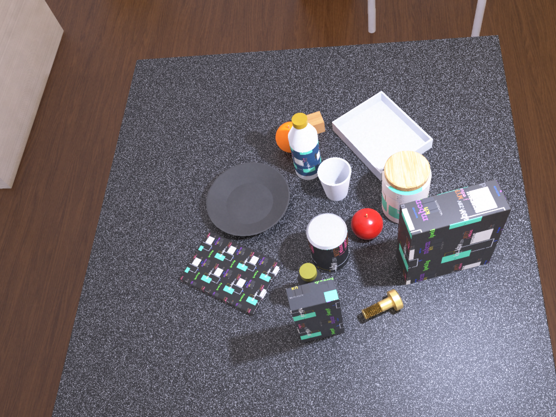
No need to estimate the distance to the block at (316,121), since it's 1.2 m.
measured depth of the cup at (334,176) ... 1.139 m.
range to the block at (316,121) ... 1.2 m.
